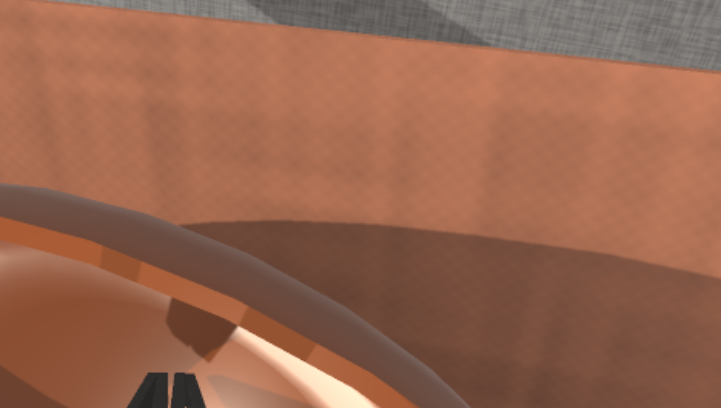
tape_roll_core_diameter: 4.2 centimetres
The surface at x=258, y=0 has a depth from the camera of 88 centimetres.
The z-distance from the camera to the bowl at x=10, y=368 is 14.7 centimetres.
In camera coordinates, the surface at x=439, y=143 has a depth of 10.5 centimetres.
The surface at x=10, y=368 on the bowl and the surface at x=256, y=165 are 7 centimetres apart.
